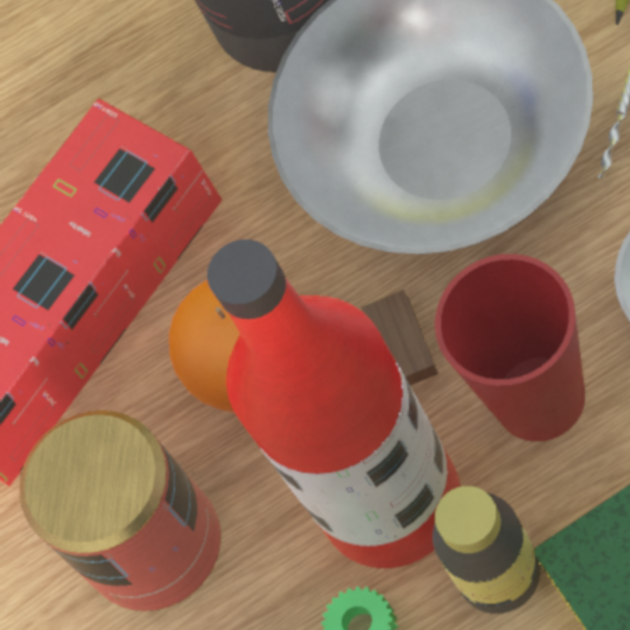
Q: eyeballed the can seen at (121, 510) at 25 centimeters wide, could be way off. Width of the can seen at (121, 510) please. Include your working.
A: Distance from the camera: about 128.0 cm
Edges: (68, 563), (172, 459)
Size in the image = sqrt((172 - 68)^2 + (563 - 459)^2) = 147 px
Focal length: about 2600 px
Physical size = distance from the camera * size in the image / focal length = 128.0 * 147 / 2600 = 7.2 cm
